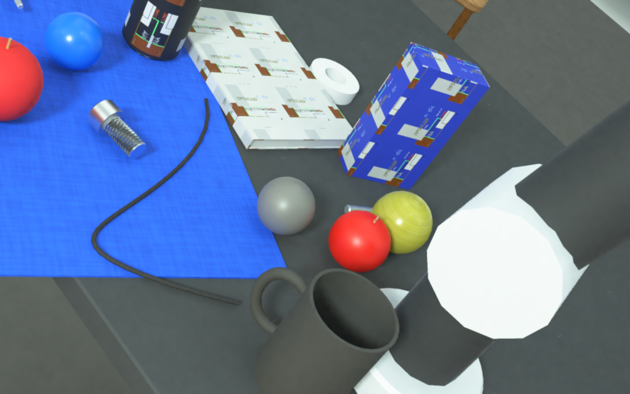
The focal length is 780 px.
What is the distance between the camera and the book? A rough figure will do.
92 cm.
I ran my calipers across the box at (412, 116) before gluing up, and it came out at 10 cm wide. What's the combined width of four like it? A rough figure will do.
40 cm.
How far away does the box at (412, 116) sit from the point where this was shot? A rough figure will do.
86 cm.
